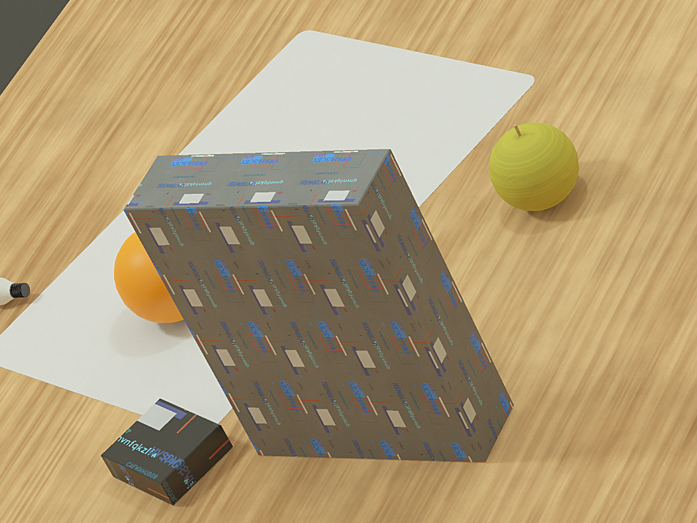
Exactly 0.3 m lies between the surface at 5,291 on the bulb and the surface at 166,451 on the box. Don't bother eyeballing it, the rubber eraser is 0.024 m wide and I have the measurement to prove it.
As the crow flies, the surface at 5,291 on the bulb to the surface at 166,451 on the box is 0.3 m.
